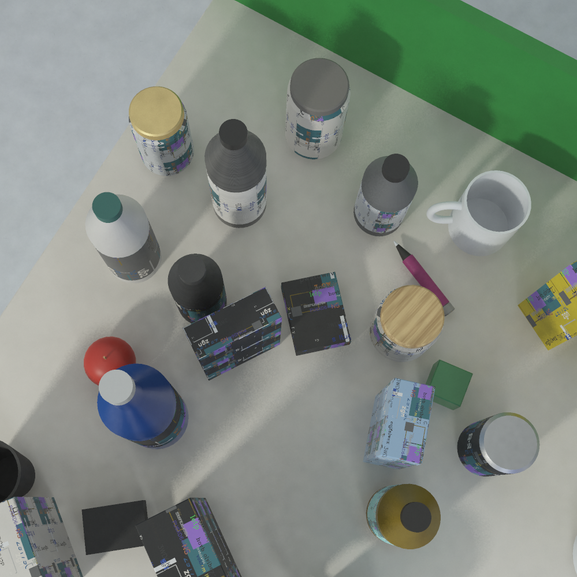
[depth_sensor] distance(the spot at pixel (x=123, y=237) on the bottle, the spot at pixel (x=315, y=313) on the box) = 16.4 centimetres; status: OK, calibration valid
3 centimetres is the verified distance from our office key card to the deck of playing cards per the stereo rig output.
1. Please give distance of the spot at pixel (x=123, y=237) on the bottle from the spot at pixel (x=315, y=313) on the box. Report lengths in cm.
16.4 cm
